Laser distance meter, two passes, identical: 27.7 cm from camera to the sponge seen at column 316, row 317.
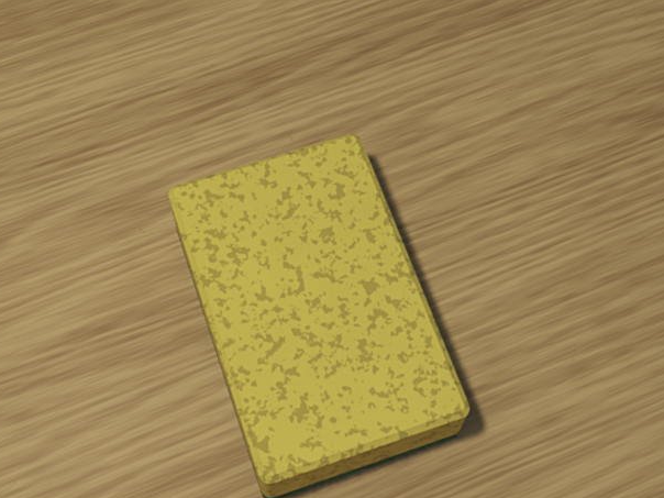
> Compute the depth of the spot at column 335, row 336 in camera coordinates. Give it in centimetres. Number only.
27.5
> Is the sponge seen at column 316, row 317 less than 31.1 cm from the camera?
yep
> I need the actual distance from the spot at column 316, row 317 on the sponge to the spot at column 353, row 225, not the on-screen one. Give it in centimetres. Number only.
2.6
